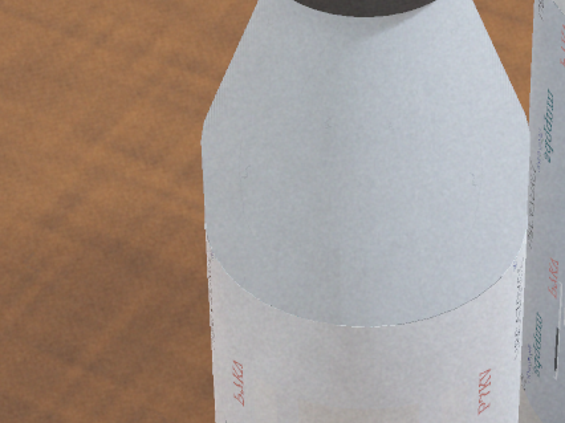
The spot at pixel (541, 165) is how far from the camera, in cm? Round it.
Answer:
50
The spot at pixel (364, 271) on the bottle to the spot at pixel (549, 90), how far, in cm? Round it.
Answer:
7
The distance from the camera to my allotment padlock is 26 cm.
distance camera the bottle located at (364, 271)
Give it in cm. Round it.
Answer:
43
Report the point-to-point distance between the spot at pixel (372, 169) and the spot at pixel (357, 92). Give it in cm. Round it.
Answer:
1
